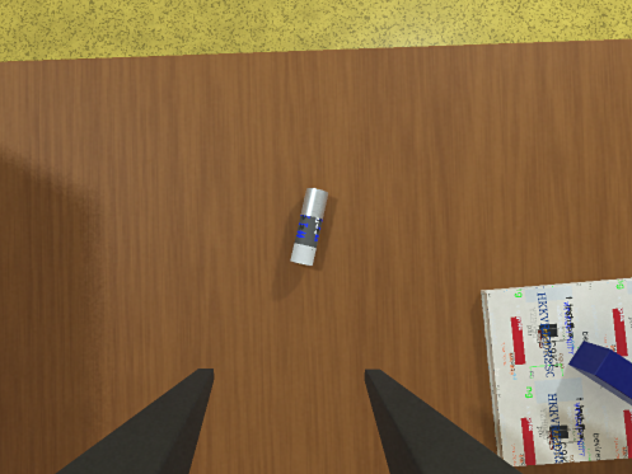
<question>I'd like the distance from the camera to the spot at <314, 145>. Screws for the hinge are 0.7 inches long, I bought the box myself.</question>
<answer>~15 inches.</answer>
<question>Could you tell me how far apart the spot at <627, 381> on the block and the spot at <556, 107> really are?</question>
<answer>~9.9 inches.</answer>
